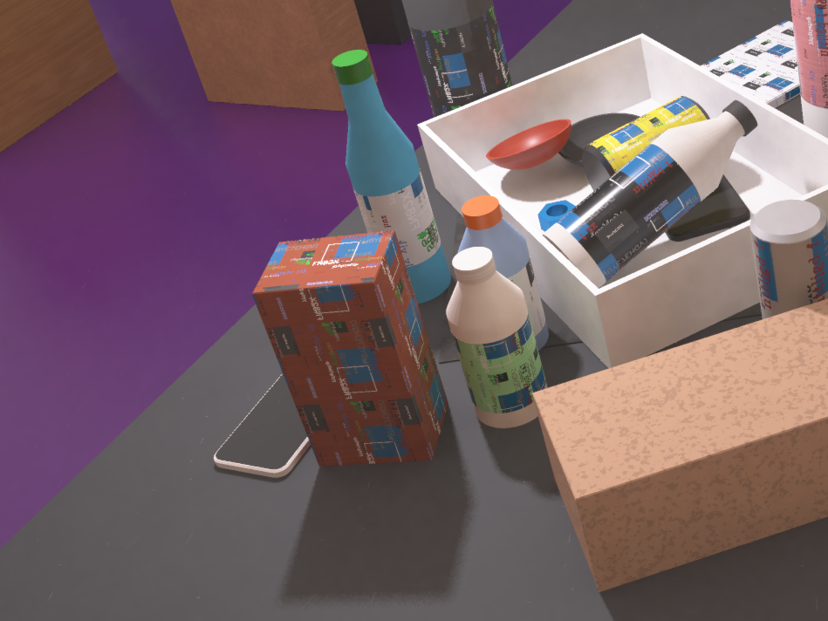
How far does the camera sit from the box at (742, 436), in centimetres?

approx. 80.4 cm

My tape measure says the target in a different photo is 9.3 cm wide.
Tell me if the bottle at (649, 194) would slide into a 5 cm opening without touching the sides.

nope

